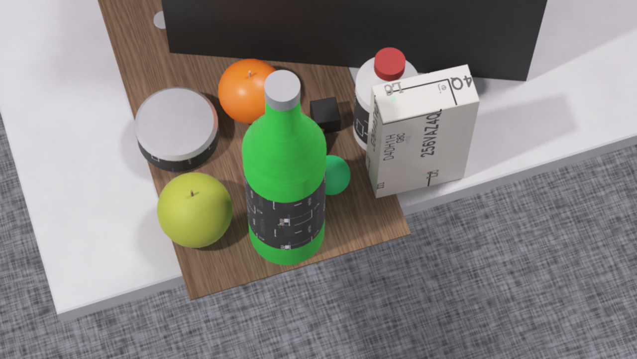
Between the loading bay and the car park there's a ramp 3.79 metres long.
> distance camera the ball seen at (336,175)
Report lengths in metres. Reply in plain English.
The distance from the camera to the ball seen at (336,175) is 1.53 metres.
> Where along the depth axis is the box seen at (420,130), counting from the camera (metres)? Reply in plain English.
The distance from the camera to the box seen at (420,130) is 1.44 metres.
